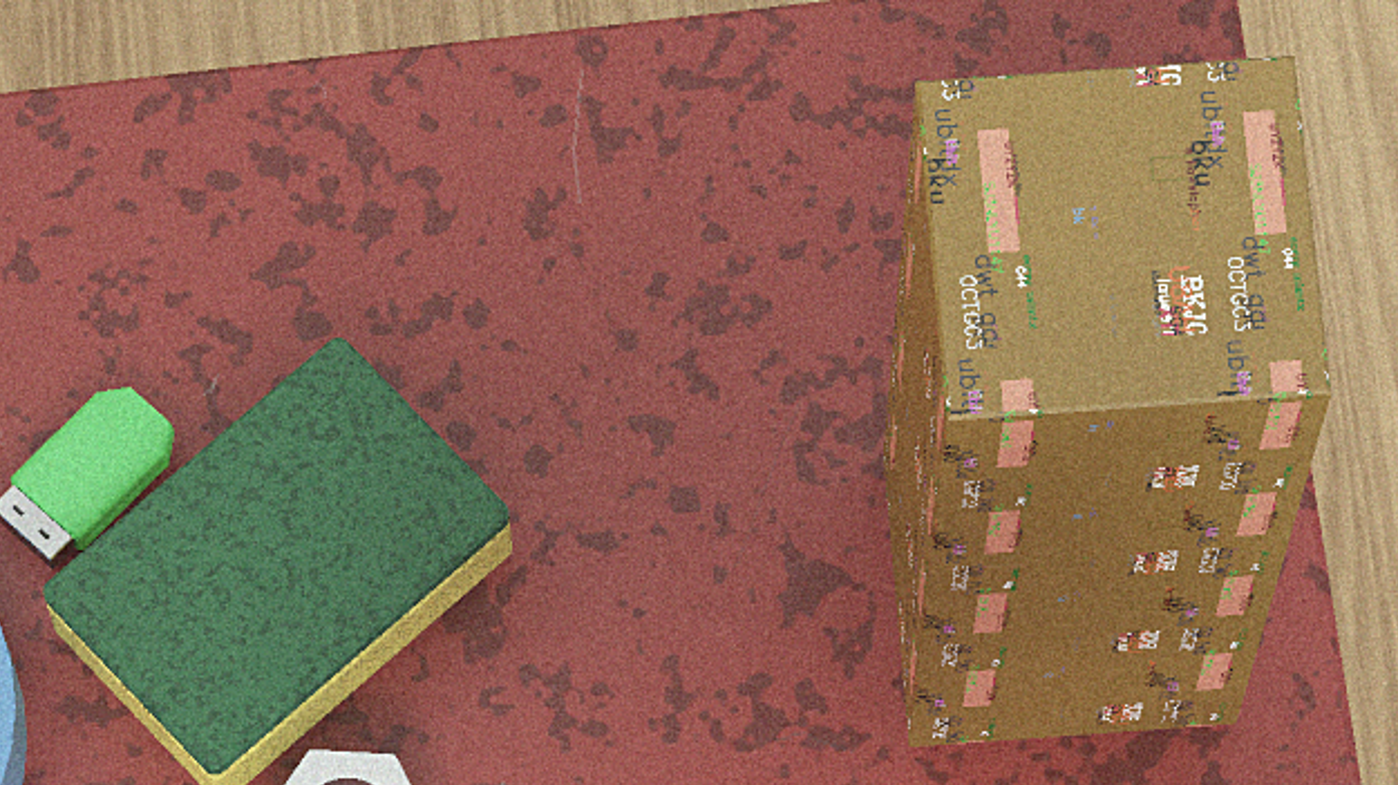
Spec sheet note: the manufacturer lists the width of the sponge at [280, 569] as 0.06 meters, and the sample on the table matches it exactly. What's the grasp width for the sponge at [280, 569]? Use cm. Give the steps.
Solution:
Real size = 6.0 cm (from the question)
So the width is 6.0 cm.
